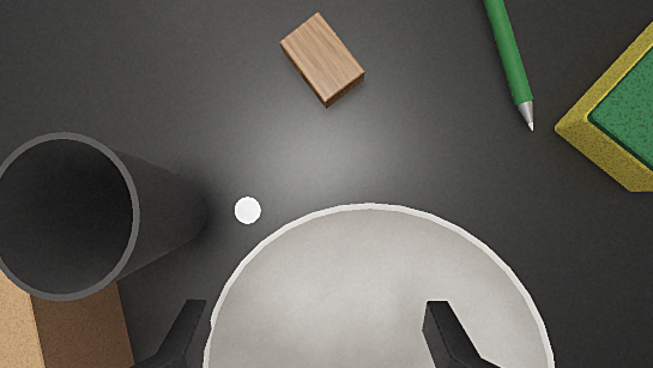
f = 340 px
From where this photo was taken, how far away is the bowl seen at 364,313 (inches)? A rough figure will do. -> approximately 9 inches
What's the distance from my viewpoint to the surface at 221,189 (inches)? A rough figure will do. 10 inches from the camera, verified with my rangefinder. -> 10 inches
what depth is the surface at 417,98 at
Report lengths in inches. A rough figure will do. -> approximately 10 inches
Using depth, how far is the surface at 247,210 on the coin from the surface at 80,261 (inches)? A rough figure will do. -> approximately 4 inches
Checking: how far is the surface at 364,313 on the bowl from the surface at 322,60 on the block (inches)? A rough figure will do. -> approximately 7 inches
